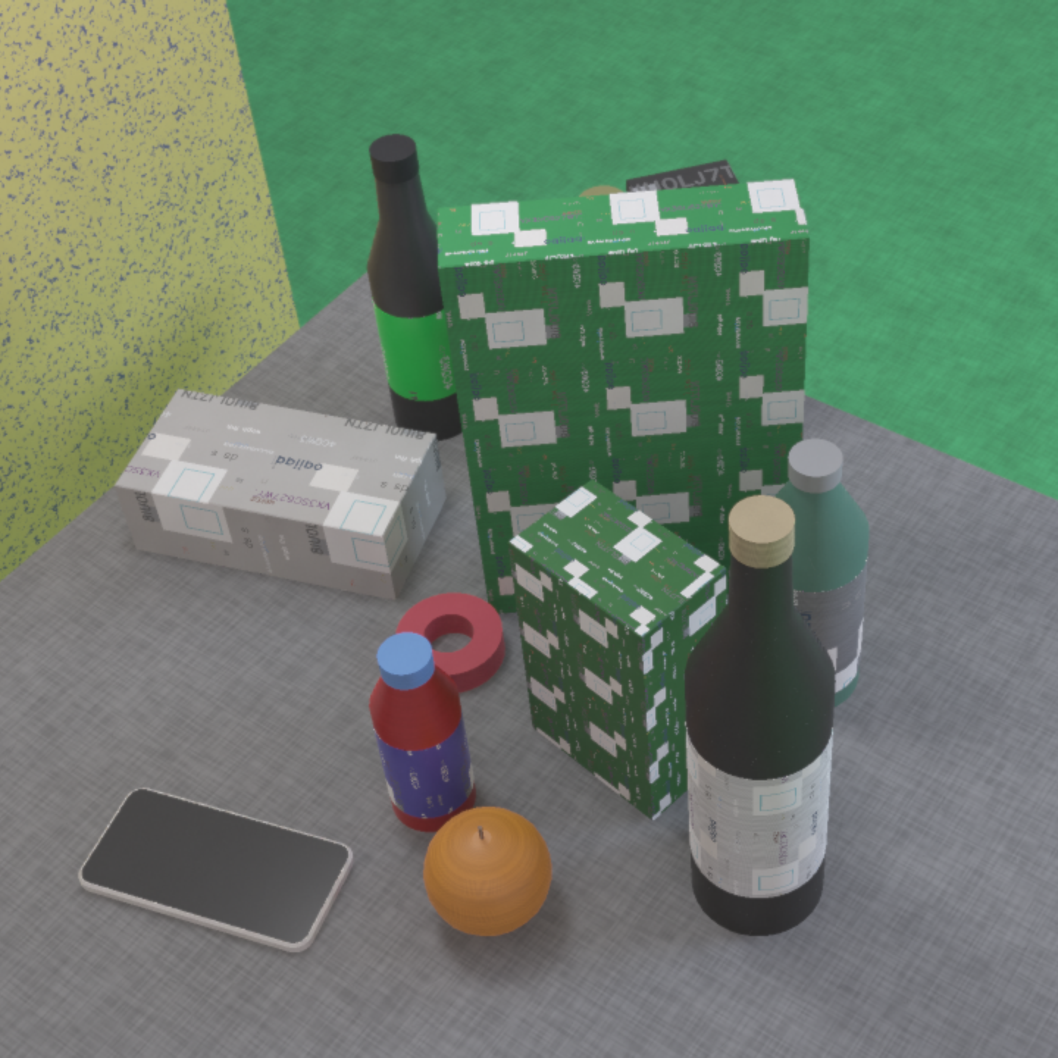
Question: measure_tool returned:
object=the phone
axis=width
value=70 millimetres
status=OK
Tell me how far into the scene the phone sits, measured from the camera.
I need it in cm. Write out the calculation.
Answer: Real span = 7.0 cm (your figure)
Endpoints: (199, 923), (232, 813)
Span in pixels = √((232 - 199)² + (923 - 813)²) = 115 px
Focal length ≈ 1860 px
Depth = focal length · real span / span in pixels = 1860 · 7.0 / 115 = 113.2 cm
